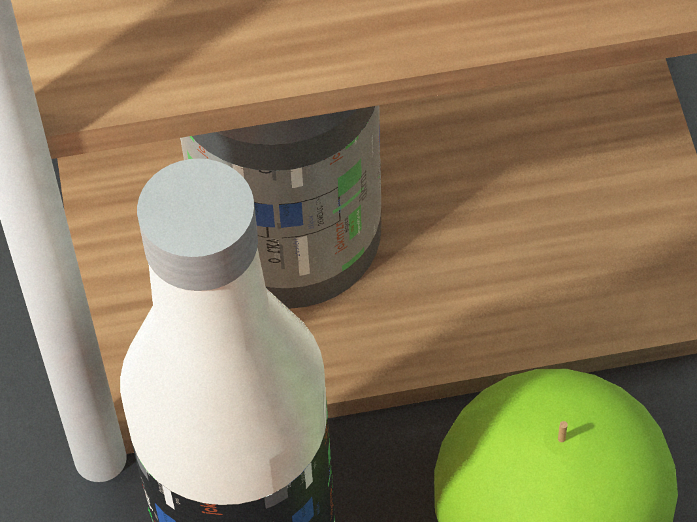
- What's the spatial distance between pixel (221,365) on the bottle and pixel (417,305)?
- 20.8 cm.
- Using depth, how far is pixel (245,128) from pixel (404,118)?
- 14.6 cm.
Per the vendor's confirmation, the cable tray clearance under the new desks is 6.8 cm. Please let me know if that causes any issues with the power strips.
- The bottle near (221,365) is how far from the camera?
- 58.8 cm.
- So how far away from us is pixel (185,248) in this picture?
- 54.3 cm.
